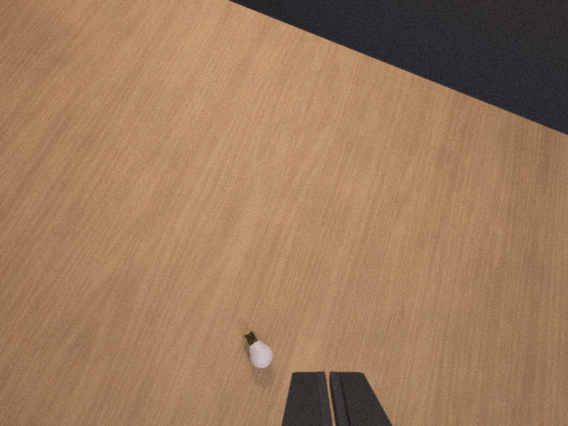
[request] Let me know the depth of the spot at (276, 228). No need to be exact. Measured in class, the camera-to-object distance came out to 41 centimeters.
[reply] 41 centimeters.
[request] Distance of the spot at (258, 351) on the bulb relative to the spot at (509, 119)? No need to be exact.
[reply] 45 centimeters.
